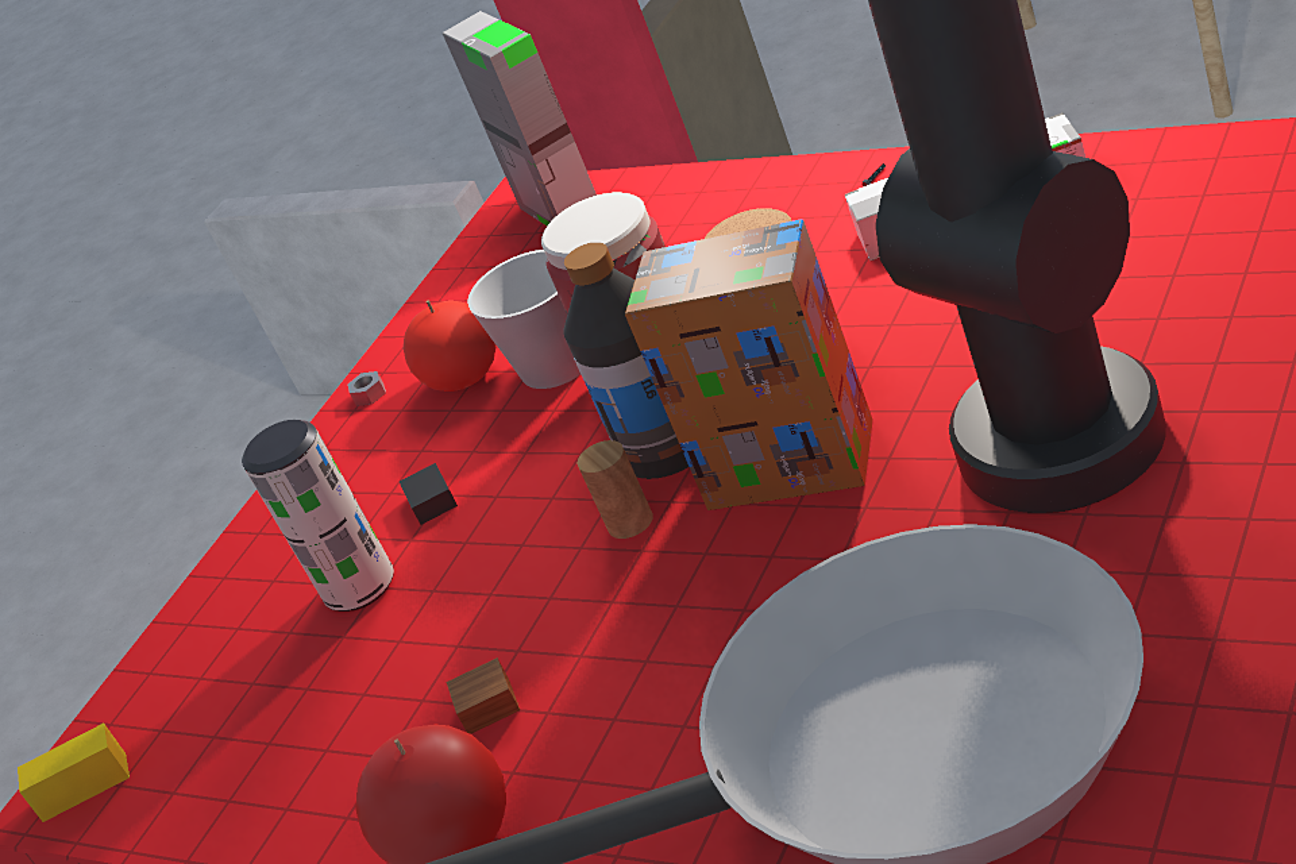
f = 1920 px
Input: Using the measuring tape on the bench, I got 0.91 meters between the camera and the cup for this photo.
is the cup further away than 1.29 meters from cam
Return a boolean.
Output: false
